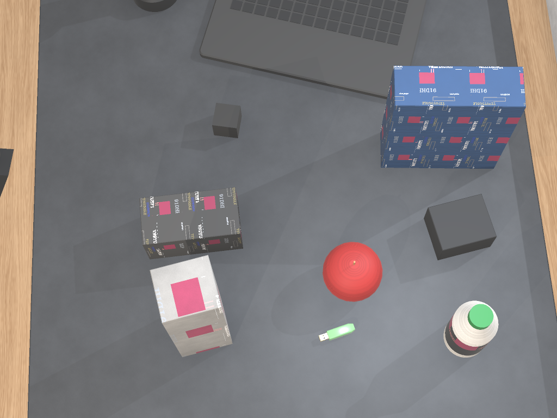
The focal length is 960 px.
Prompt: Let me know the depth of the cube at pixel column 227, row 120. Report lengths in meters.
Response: about 1.39 metres

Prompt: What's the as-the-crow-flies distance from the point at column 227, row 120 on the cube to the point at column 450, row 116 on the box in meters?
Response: about 0.34 metres

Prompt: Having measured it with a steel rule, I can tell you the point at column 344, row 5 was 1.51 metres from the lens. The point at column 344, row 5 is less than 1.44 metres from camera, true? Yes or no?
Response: no

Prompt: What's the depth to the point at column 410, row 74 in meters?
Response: about 1.24 metres

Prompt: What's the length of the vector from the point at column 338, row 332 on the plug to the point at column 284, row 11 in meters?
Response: about 0.52 metres

